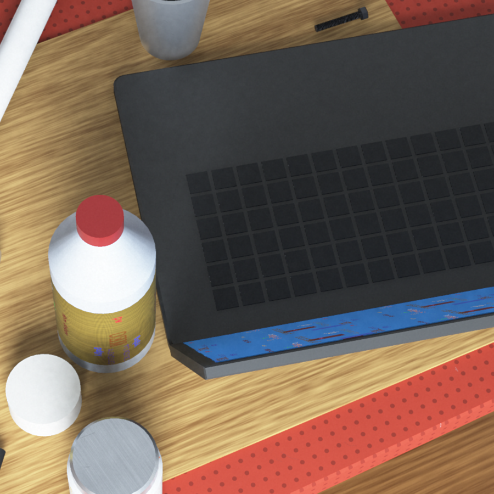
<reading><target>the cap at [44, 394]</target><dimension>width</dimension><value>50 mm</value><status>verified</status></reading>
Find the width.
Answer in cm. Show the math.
Physical size = 5.0 cm (as stated)
Answer: 5.0 cm
